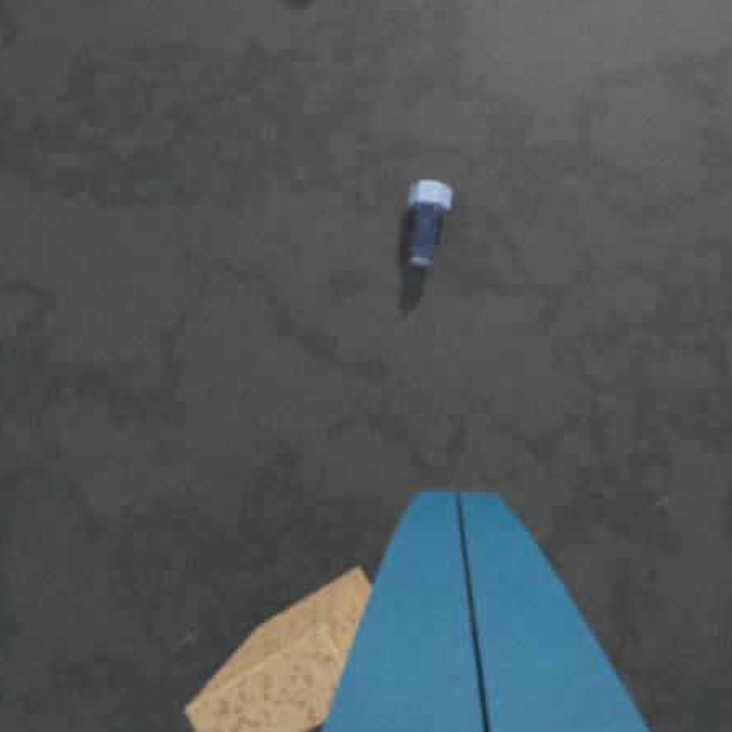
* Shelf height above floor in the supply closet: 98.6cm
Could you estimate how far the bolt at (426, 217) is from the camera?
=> 30cm.
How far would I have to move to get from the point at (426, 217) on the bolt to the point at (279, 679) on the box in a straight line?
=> 21.4cm.
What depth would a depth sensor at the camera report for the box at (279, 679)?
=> 22.6cm.
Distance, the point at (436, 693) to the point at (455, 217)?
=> 27cm.
